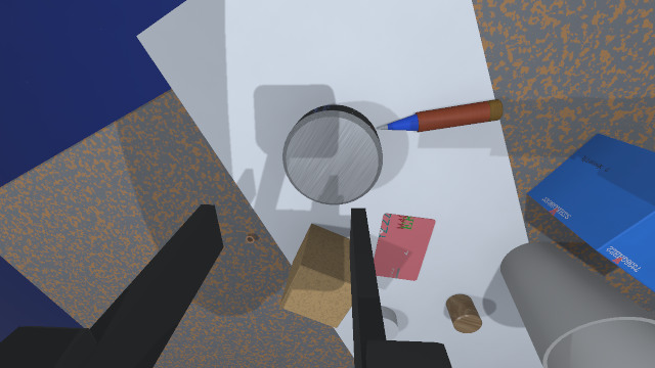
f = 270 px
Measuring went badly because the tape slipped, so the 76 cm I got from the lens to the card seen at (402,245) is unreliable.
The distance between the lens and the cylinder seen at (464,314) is 29.7 cm.
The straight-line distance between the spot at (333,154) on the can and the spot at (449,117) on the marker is 9.9 cm.
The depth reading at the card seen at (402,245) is 29.8 cm.
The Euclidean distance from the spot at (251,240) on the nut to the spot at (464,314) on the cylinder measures 24.9 cm.
